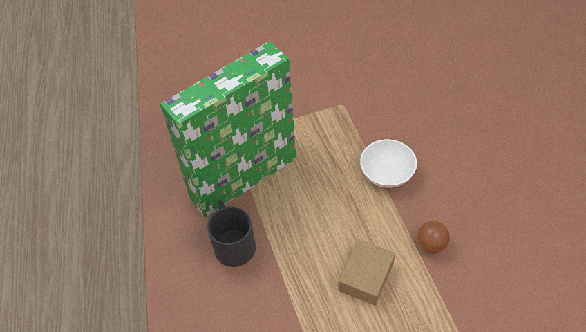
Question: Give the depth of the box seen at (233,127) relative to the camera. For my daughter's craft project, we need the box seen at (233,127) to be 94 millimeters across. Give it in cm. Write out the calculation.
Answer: True span ≈ 22.4 cm
Edge pixels: (178, 162), (291, 98)
Span in the image = sqrt((291 - 178)^2 + (162 - 98)^2) = 130 px
Focal length ≈ 700 px
Depth = focal length * true span / span in the image = 700 * 22.4 / 130 = 120.6 cm
